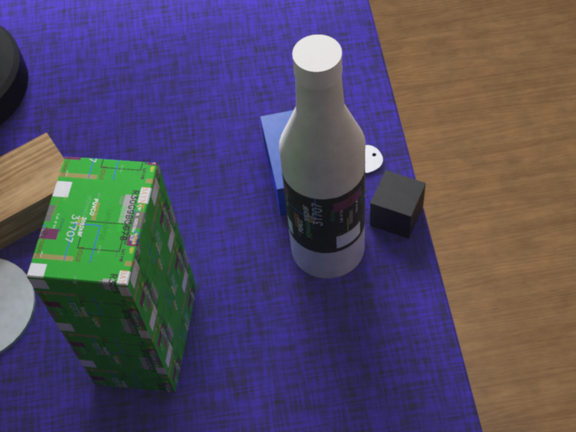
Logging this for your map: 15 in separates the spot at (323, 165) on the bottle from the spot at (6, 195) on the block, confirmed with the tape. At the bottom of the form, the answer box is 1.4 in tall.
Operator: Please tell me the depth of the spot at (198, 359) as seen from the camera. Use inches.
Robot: 36 in
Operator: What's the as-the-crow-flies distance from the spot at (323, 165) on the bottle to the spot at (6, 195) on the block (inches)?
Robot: 15 in
